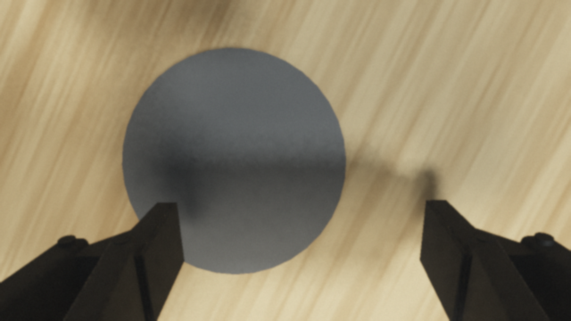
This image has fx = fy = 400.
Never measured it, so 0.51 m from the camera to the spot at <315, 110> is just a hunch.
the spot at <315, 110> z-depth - 0.15 m.
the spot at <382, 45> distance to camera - 0.15 m.
